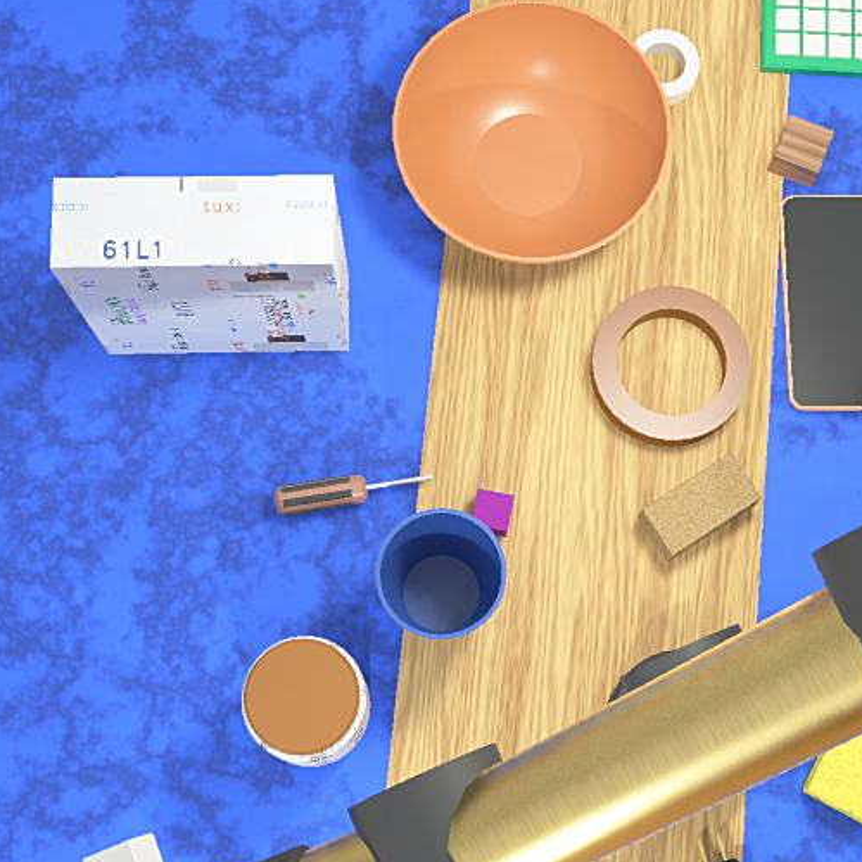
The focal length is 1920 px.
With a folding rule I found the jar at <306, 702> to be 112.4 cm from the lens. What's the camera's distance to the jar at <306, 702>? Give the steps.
Depth = 112.4 cm, as given
No estimate is needed, so the answer is 112.4 cm.
